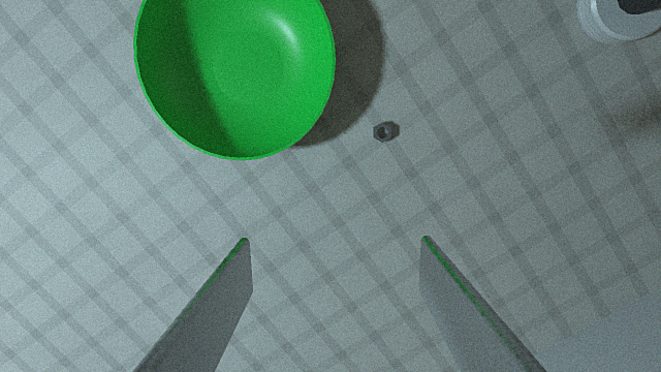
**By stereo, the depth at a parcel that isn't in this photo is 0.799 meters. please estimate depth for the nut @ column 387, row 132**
~0.343 meters

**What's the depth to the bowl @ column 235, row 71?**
~0.333 meters

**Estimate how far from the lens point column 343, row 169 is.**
~0.36 meters

